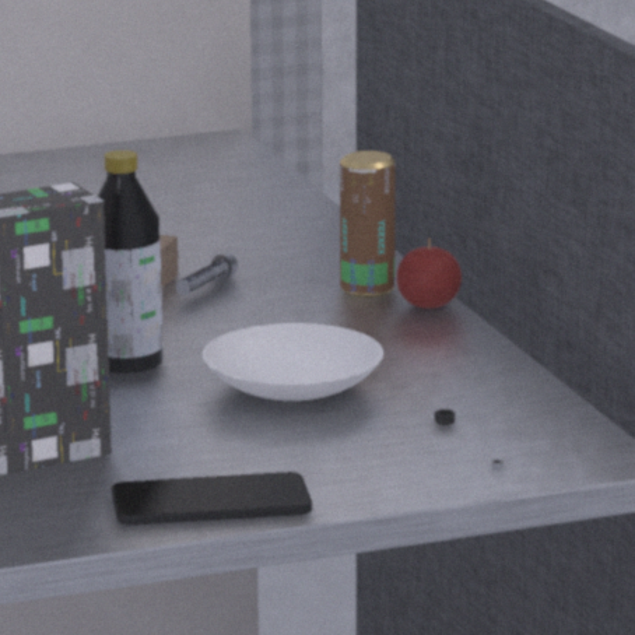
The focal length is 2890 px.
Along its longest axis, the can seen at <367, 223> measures 14 cm.
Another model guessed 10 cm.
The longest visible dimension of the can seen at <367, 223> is 14 cm.
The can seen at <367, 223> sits 277 cm from the camera.
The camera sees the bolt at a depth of 283 cm.
